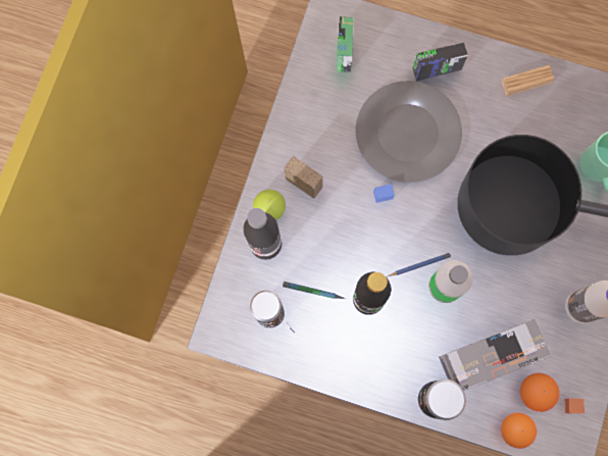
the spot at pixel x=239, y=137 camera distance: 2.2 m
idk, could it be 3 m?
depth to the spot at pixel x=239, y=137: 2.2 m
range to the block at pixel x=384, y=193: 1.5 m
